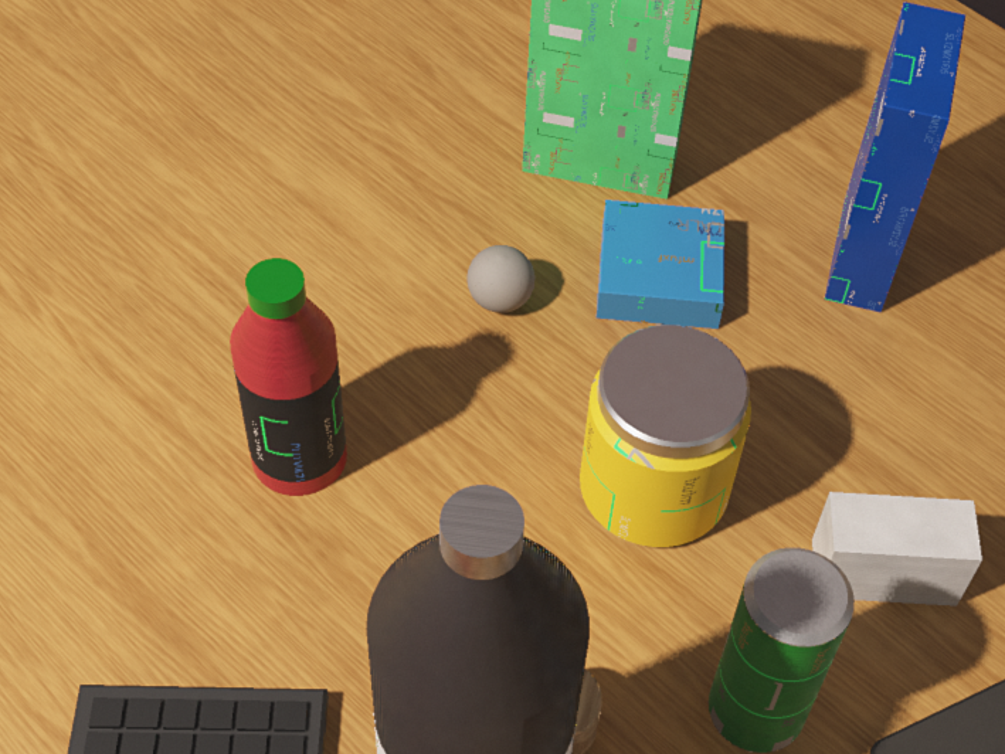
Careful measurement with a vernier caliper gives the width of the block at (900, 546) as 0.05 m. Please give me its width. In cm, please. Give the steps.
True size ≈ 5.0 cm (from the question)
Answer: 5.0 cm
